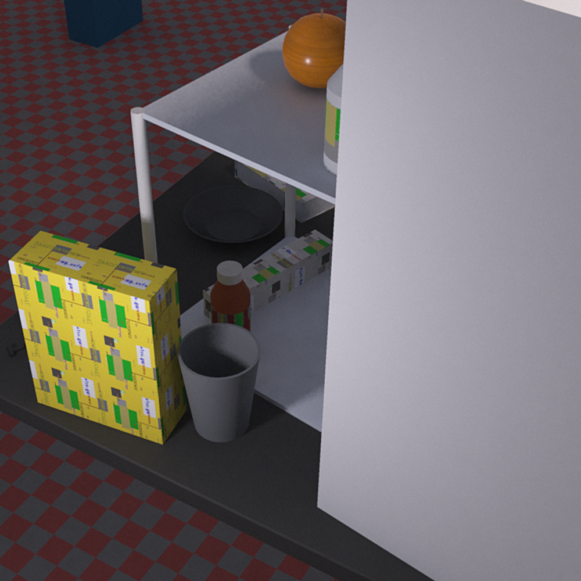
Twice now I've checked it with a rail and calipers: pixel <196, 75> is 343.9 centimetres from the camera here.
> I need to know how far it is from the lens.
The depth is 343.9 centimetres.
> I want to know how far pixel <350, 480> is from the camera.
Depth: 88.4 centimetres.
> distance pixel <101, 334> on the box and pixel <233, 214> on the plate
It comes to 42 centimetres.
